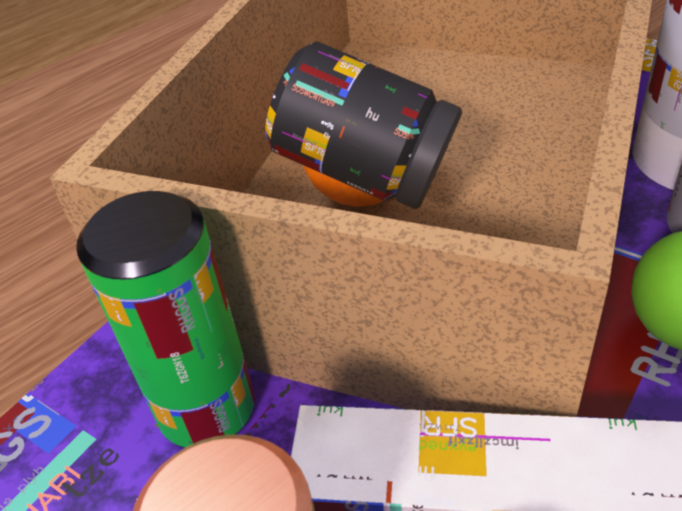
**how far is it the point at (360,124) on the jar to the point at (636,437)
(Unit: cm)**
19.8 centimeters.

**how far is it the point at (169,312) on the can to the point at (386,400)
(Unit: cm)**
13.6 centimeters.

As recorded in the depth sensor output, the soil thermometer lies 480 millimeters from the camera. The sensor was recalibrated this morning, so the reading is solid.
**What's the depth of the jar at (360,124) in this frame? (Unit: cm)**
37.4 centimeters.

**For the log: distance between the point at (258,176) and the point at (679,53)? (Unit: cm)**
28.8 centimeters.

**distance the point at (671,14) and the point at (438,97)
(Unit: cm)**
19.5 centimeters.

